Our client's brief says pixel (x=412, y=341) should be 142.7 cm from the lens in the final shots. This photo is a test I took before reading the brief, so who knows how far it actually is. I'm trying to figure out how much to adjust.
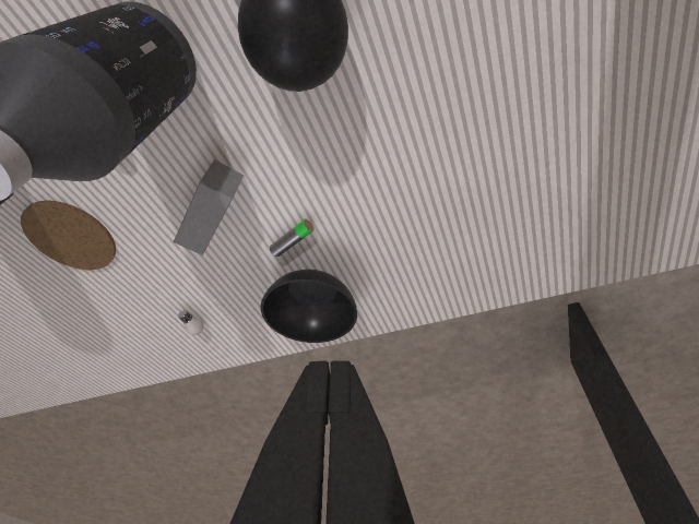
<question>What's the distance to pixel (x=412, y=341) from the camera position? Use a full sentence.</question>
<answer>In camera coordinates, pixel (x=412, y=341) has a depth of 159.1 cm.</answer>
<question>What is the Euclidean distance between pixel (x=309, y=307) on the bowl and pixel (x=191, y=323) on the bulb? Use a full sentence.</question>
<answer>From pixel (x=309, y=307) on the bowl to pixel (x=191, y=323) on the bulb it is 14.6 cm.</answer>
